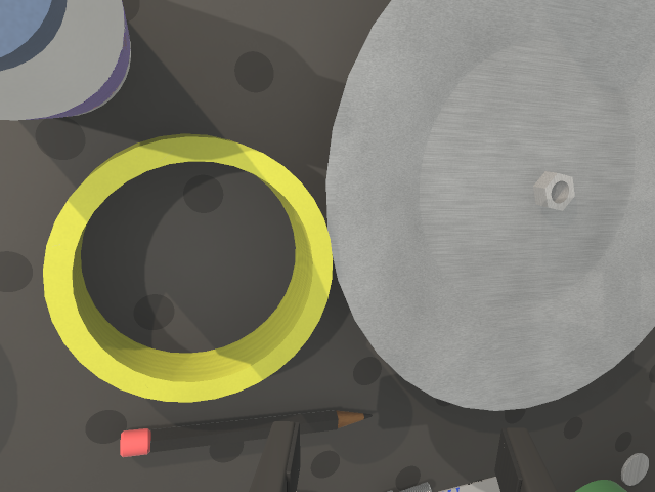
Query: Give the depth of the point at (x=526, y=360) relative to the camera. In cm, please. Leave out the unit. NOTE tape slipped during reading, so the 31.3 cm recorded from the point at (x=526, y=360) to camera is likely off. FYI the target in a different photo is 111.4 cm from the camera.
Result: 24.7
